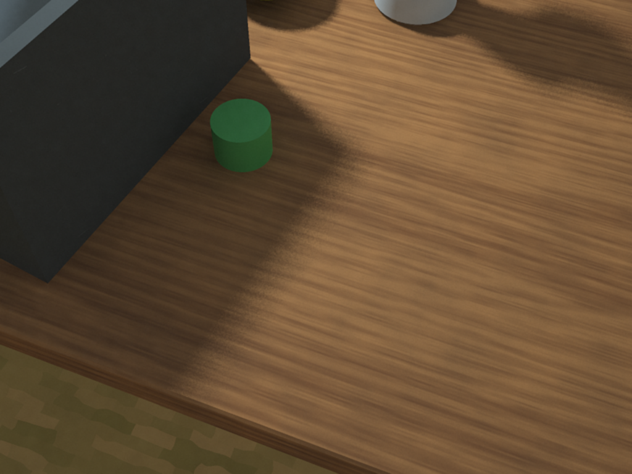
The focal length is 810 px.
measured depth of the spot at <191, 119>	0.635 metres
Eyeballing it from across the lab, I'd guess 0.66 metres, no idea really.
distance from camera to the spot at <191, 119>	0.635 metres
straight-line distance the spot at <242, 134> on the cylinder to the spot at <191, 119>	0.067 metres
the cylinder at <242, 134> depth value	0.589 metres
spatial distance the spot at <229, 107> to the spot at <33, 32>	0.185 metres
